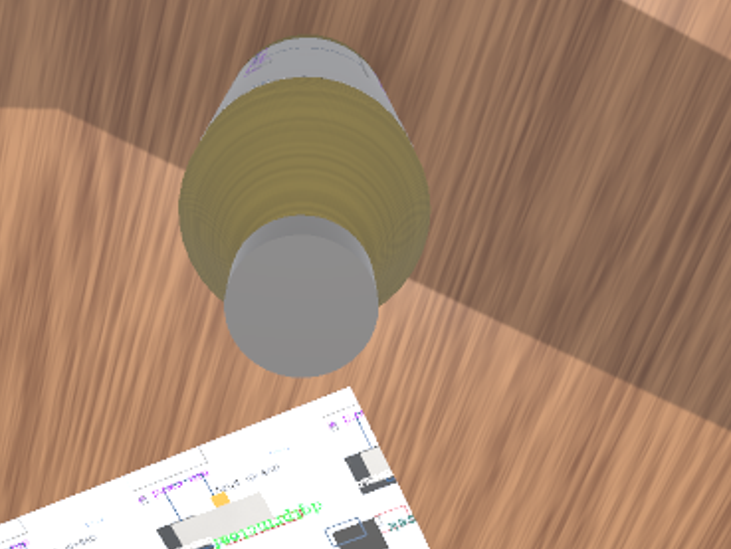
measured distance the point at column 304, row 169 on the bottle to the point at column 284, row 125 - 0.02 m.
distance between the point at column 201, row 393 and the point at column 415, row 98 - 0.17 m.
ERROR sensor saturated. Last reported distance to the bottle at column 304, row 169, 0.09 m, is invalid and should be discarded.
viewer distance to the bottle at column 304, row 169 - 0.2 m.
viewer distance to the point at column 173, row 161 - 0.37 m.
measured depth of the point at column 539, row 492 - 0.44 m.
